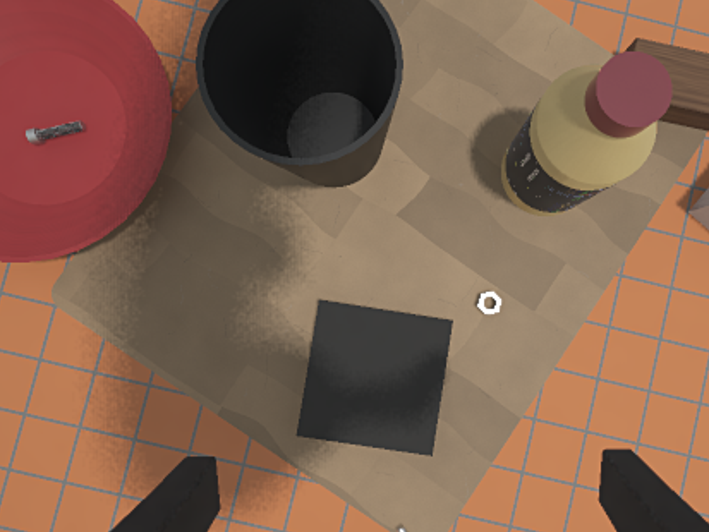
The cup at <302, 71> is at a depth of 299 millimetres.
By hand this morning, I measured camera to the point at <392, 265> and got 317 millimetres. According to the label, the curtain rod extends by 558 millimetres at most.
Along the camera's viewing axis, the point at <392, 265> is 317 millimetres out.
